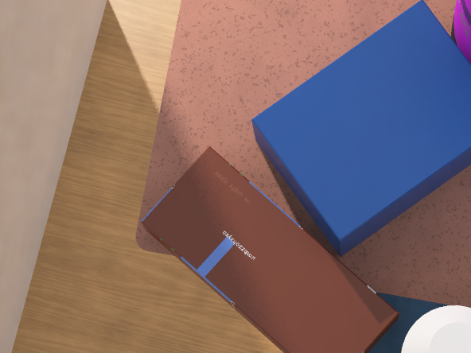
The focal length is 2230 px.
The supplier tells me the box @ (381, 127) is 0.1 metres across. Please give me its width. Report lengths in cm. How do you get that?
Real span ≈ 10.0 cm (given)
So the width is 10.0 cm.
